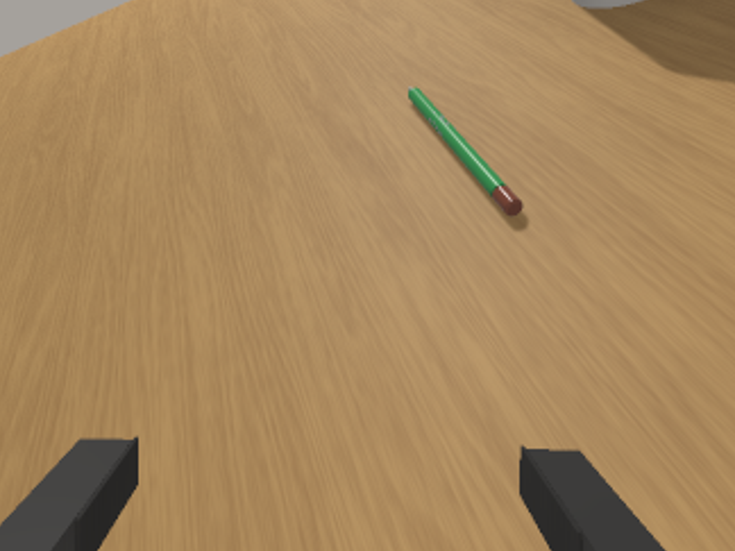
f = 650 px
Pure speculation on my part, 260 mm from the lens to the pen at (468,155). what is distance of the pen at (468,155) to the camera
280 mm

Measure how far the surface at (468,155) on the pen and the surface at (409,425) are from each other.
128 mm

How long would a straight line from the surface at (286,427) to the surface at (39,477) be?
92 mm

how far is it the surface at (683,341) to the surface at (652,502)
50 mm

